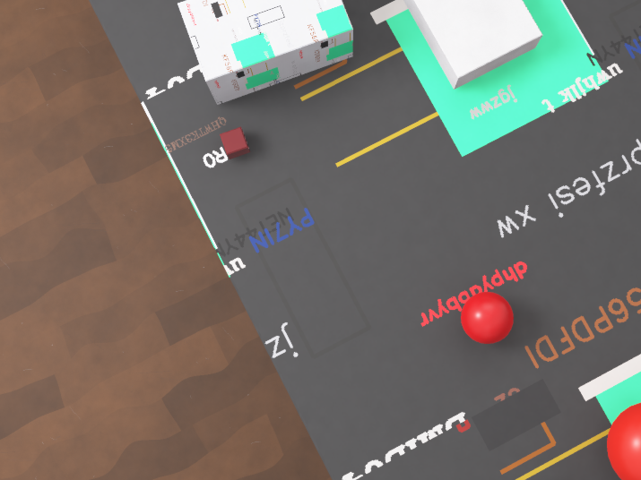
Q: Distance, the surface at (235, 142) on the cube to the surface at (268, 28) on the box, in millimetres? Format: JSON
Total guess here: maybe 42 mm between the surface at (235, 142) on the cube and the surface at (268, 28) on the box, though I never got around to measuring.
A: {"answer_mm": 102}
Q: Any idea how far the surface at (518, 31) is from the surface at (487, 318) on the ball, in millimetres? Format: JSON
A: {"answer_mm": 246}
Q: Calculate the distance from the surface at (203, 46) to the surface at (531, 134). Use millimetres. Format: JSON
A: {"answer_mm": 291}
